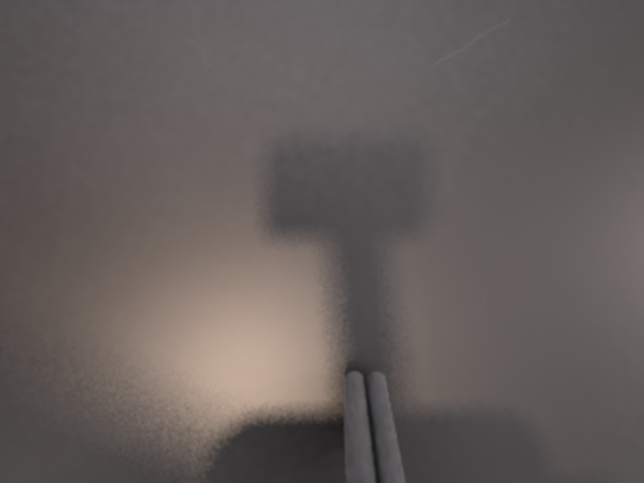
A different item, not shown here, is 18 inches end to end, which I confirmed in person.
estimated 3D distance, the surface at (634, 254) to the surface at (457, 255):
2 inches
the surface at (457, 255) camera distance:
5.1 inches
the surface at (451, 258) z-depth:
5.1 inches
